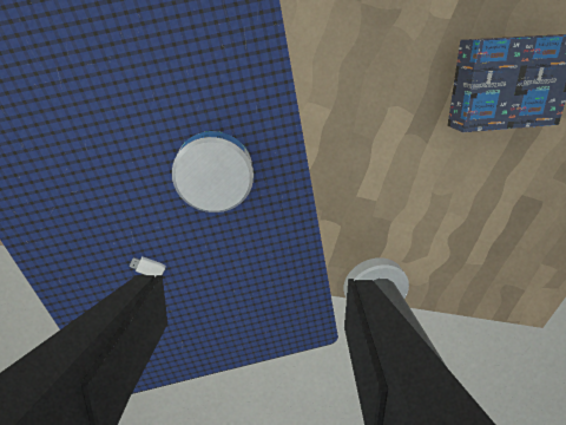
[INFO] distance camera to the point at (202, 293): 487 millimetres
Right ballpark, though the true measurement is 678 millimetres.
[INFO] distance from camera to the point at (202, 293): 678 millimetres
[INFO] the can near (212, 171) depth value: 526 millimetres
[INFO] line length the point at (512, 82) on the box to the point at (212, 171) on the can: 460 millimetres
